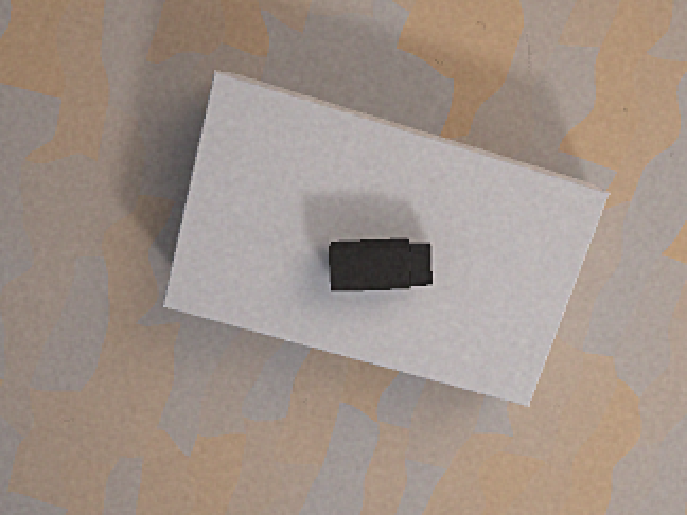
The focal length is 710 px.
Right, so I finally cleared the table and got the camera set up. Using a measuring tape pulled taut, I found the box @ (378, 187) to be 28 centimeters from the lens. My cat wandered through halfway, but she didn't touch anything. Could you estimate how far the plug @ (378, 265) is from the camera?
27.2 centimeters.

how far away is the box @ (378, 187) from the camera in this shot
28 centimeters.

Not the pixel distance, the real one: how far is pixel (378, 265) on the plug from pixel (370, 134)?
5.1 centimeters.

